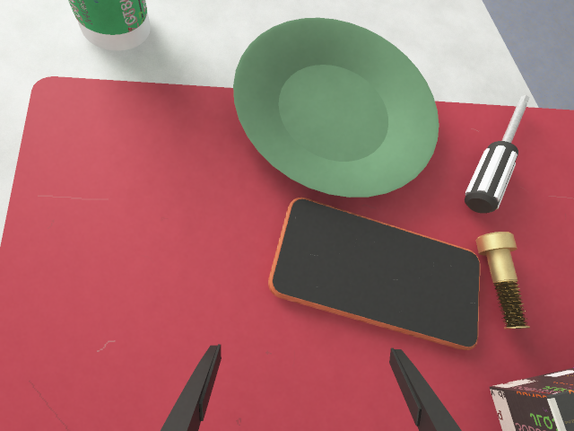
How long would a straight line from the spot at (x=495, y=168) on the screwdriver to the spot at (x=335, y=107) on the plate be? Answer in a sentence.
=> The direct distance between the spot at (x=495, y=168) on the screwdriver and the spot at (x=335, y=107) on the plate works out to 134 mm.
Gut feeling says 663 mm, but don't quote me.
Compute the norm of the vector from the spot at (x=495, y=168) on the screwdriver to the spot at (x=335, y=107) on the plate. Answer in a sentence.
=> The Euclidean distance from the spot at (x=495, y=168) on the screwdriver to the spot at (x=335, y=107) on the plate measures 134 mm.
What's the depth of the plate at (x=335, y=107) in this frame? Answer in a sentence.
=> The plate at (x=335, y=107) has a depth from the camera of 283 mm.
